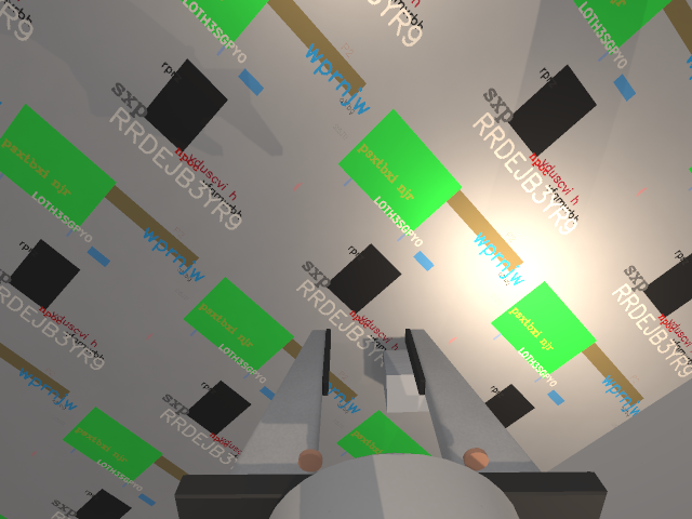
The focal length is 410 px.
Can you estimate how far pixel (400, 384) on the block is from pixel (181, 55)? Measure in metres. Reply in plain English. The distance is about 0.277 meters.
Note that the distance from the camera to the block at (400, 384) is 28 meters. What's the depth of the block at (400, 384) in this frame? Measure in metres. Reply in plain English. I think there's been a mix-up: it looks like 0.313 meters, not 28 meters.
